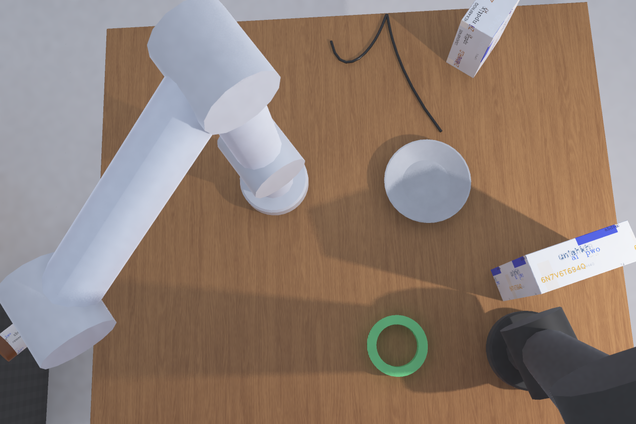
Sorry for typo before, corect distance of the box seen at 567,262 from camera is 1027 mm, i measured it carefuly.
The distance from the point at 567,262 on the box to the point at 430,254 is 329 mm.
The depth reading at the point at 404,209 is 1298 mm.
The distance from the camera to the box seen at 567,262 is 1027 mm.
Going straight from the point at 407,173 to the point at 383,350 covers 395 mm.
